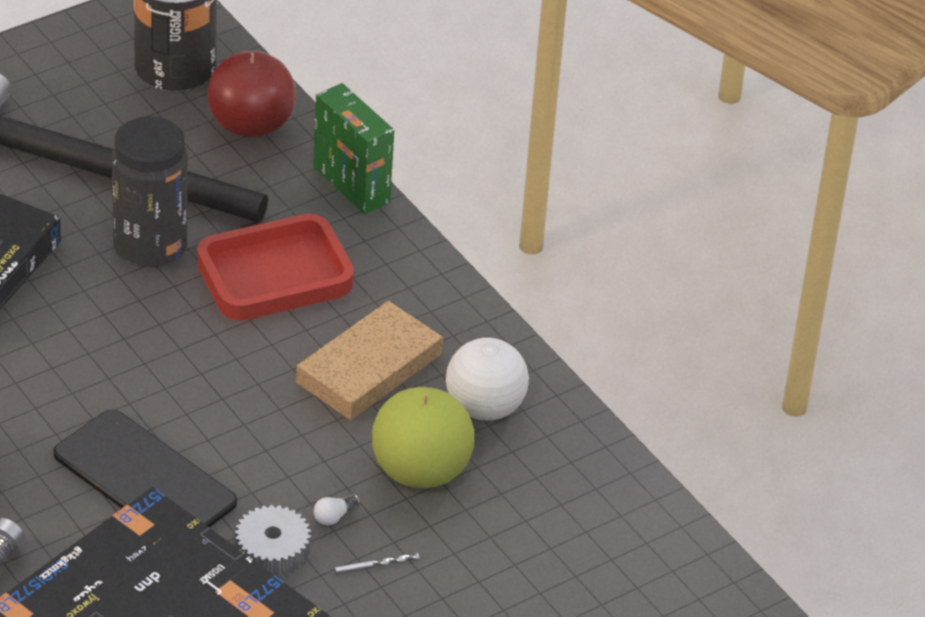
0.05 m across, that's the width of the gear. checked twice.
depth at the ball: 2.29 m
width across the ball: 0.05 m
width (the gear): 0.05 m
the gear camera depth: 2.22 m
